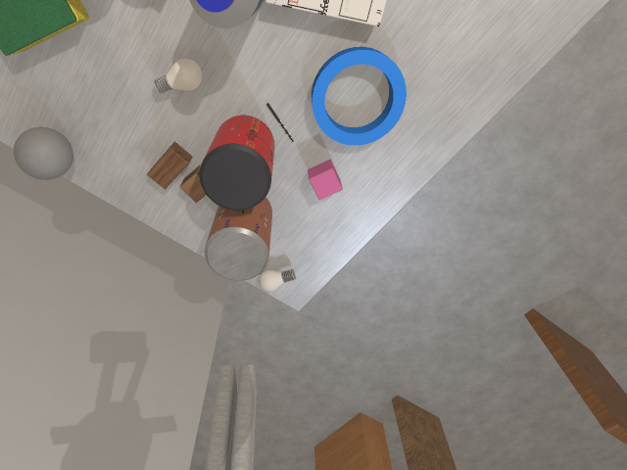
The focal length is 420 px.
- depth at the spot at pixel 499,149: 118.7 cm
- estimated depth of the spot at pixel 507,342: 158.2 cm
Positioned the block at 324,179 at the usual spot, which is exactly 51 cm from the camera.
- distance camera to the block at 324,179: 51 cm
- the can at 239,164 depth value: 41.1 cm
